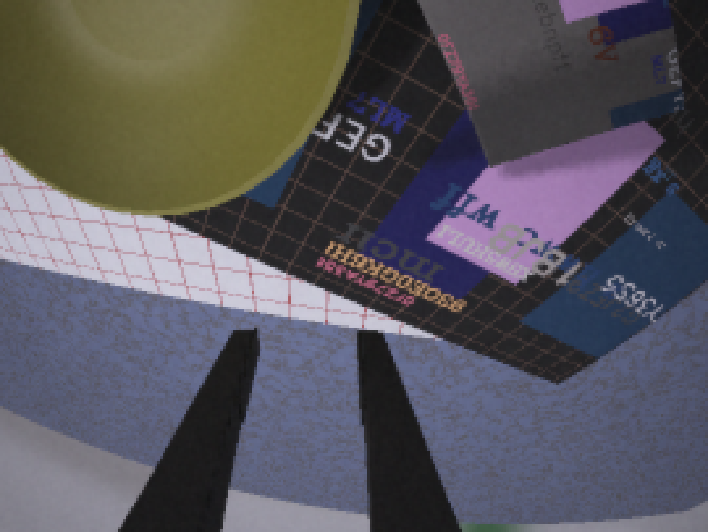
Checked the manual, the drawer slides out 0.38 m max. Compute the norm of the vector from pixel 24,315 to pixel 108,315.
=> 0.786 m.
